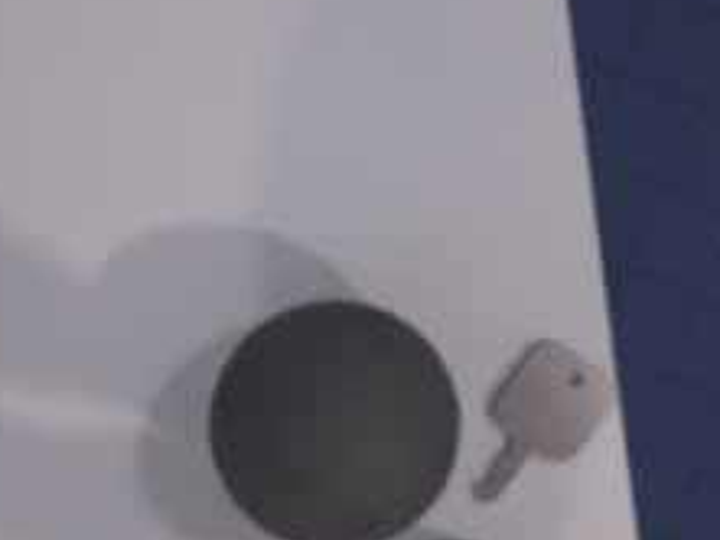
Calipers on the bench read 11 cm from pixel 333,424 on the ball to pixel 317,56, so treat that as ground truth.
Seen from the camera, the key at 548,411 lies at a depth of 30.3 cm.
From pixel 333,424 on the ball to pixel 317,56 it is 11 cm.
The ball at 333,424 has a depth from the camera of 23.4 cm.
